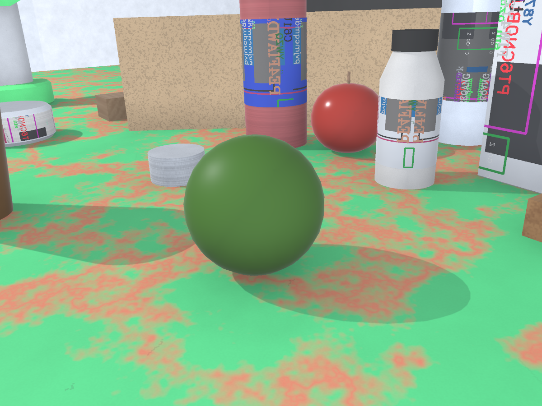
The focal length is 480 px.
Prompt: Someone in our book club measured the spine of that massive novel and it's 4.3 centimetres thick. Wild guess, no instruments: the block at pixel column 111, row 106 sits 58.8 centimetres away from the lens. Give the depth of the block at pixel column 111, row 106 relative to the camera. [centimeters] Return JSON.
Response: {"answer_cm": 59.3}

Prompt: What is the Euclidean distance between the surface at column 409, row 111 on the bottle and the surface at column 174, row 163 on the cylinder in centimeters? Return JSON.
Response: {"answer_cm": 17}

